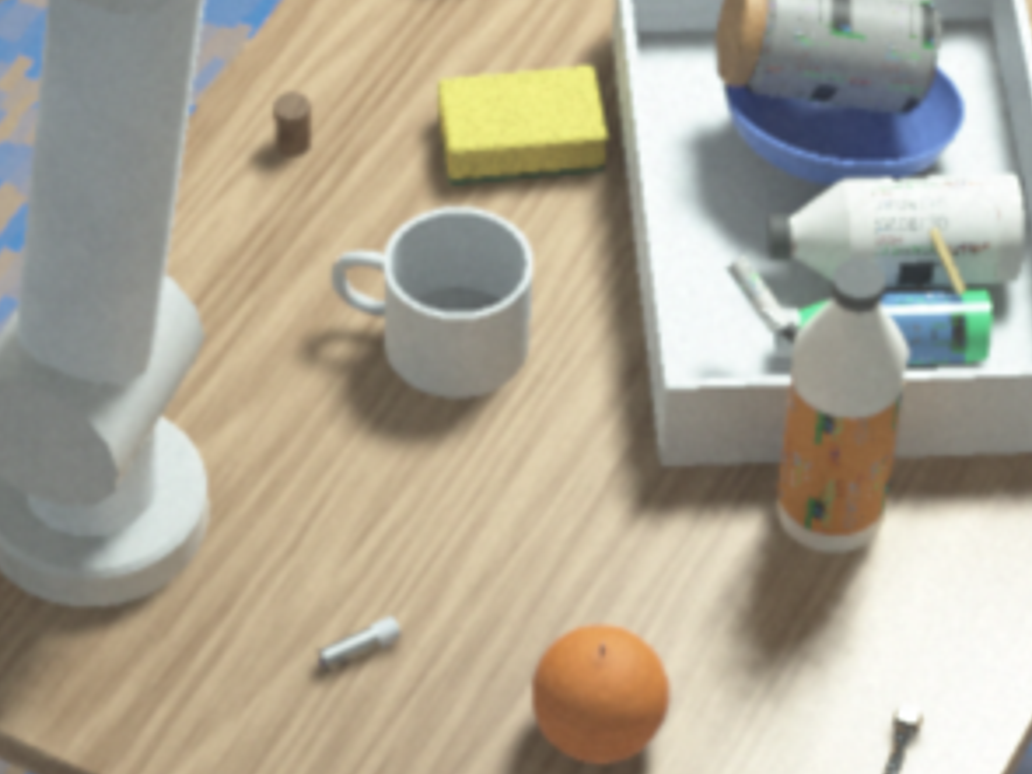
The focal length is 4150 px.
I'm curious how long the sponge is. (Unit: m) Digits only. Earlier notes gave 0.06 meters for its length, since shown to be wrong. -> 0.1
